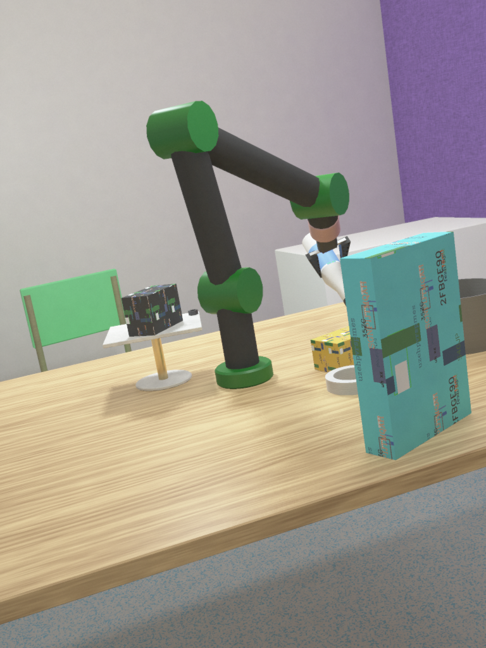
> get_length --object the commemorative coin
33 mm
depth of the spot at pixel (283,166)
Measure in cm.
143.2

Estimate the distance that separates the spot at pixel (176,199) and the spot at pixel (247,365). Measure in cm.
275.8

